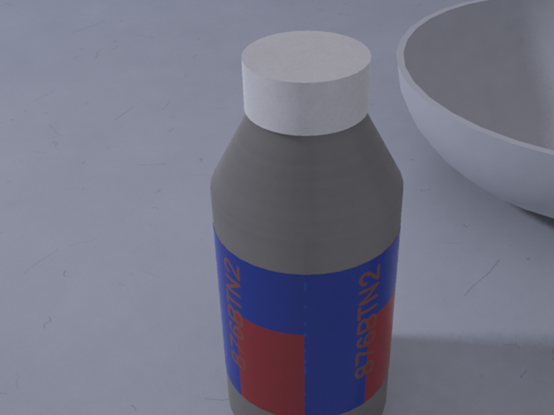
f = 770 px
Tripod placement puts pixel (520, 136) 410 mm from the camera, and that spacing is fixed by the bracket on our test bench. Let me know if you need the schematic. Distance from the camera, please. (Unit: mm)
410 mm

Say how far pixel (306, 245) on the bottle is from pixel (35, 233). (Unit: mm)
194 mm

